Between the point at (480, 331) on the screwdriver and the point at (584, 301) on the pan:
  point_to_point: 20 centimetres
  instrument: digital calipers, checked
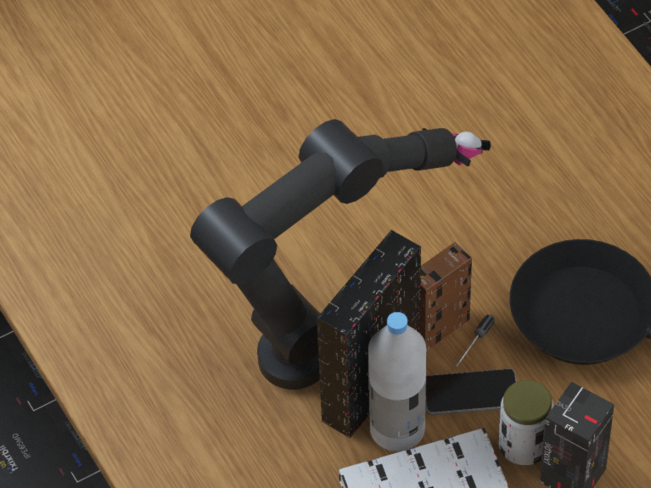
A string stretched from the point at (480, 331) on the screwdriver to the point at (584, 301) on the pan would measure 20 centimetres.
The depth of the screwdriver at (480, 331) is 469 centimetres.
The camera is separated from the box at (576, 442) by 436 centimetres.
